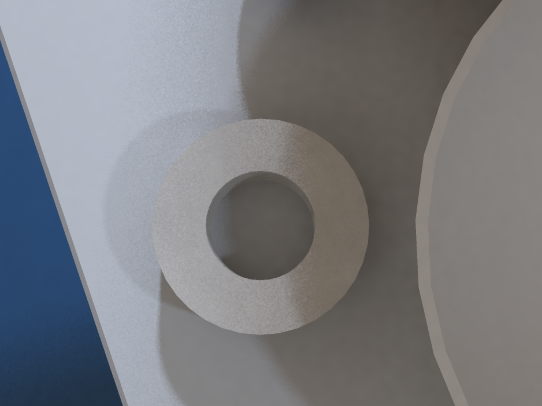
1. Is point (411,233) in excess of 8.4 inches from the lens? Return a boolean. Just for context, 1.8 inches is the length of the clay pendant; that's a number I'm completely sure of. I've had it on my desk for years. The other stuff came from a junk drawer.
true
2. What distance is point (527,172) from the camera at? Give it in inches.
9.5 inches or so.
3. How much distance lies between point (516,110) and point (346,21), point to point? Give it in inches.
~2.5 inches
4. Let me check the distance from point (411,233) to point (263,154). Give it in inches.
Roughly 2.1 inches.
